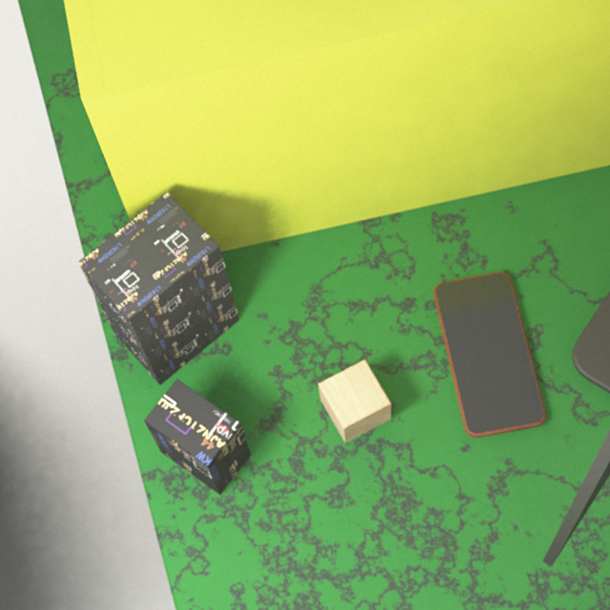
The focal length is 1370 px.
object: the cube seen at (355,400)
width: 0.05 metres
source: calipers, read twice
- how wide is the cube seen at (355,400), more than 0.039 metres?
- yes
